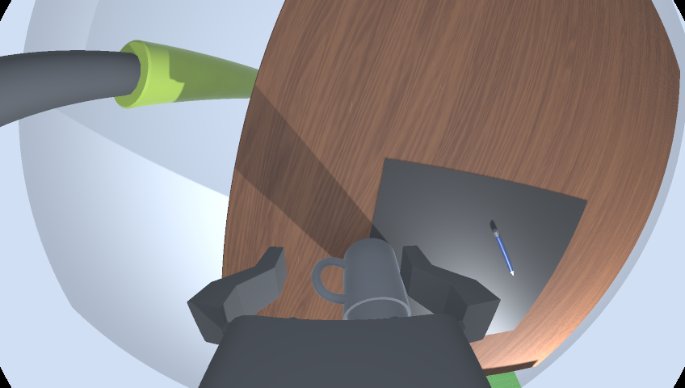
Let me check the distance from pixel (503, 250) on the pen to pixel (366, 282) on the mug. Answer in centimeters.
22.1 cm
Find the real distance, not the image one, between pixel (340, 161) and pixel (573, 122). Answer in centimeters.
34.3 cm
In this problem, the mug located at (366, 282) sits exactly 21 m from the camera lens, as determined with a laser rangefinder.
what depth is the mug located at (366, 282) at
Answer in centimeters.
Roughly 21.3 cm. The 21 m figure must have the wrong number or unit.
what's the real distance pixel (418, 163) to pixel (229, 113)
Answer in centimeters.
100.6 cm
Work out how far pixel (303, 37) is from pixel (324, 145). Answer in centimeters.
11.6 cm
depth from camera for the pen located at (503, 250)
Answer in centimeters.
28.3 cm
